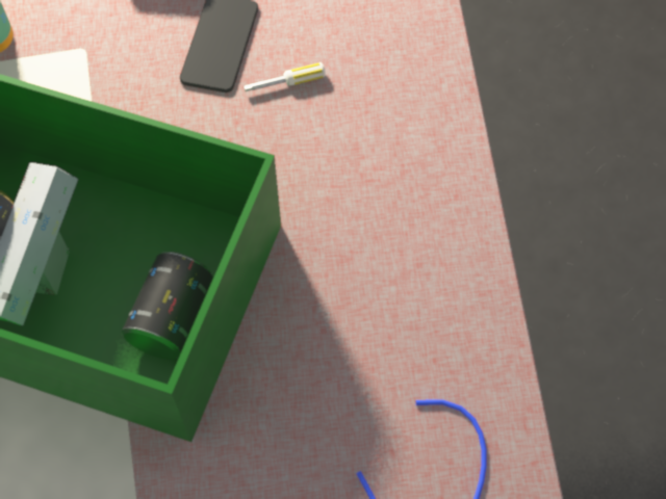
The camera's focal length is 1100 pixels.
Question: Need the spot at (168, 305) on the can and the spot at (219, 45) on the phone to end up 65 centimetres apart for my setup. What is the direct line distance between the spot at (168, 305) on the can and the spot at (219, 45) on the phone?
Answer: around 43 centimetres

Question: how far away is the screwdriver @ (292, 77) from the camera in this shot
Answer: around 147 centimetres

